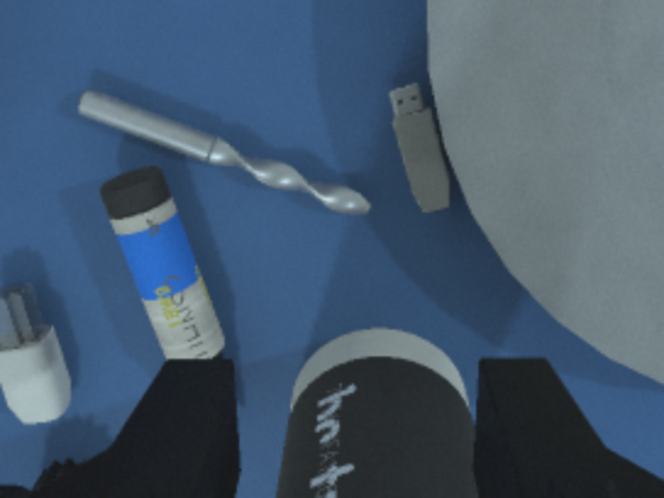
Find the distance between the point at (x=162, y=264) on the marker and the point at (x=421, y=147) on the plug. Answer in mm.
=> 74
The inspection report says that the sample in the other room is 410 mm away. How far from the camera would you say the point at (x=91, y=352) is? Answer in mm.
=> 210
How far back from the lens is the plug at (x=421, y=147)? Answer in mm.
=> 174
